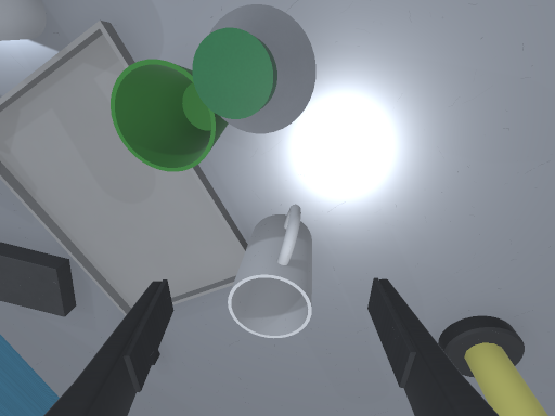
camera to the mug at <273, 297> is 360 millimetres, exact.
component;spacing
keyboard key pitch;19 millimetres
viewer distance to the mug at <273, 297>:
360 millimetres
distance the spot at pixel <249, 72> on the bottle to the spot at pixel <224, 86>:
13 millimetres
